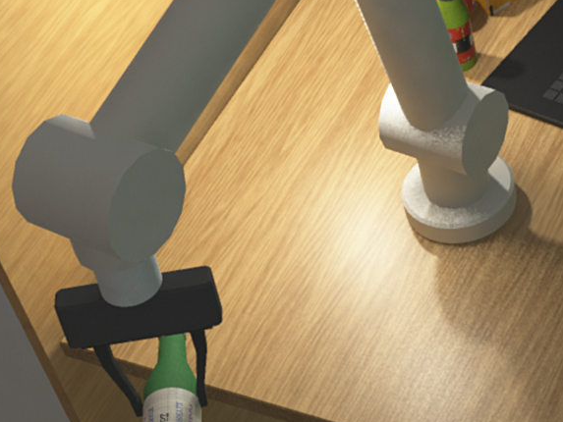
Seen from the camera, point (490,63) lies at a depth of 2.38 m.
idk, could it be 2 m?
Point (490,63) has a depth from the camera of 2.38 m.
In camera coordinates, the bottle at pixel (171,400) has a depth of 1.77 m.
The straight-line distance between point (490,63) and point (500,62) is 0.02 m.
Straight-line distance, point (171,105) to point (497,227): 0.68 m.
